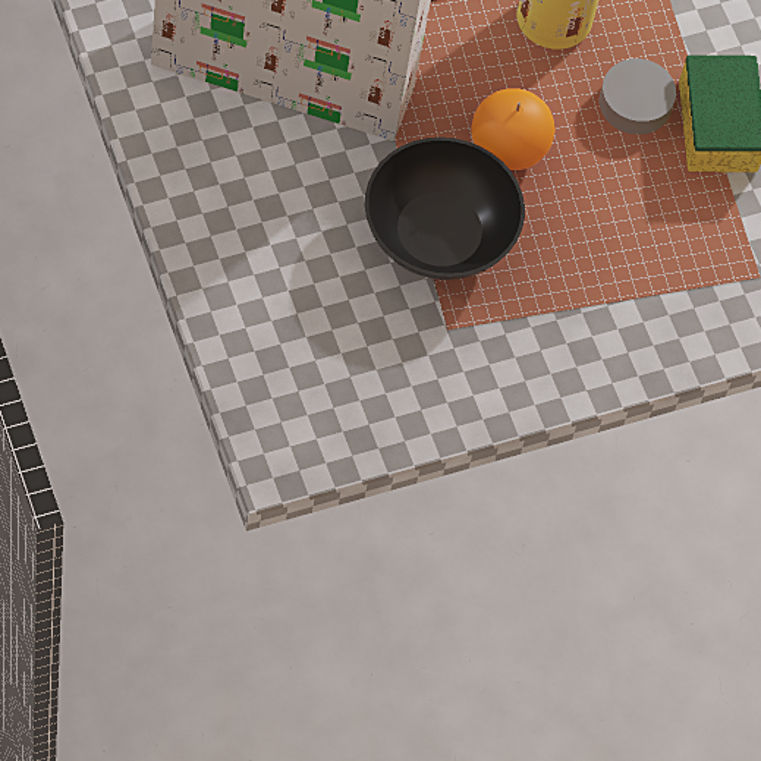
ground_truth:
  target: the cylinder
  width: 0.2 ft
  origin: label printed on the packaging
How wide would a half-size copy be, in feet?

It works out to 0.1 ft.

